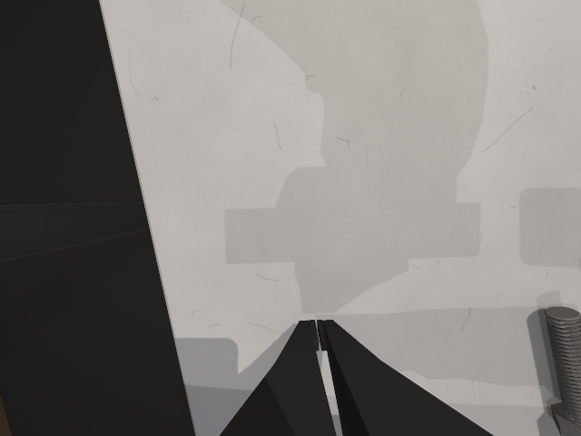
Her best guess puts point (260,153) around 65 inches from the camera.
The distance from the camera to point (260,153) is 4.7 inches.
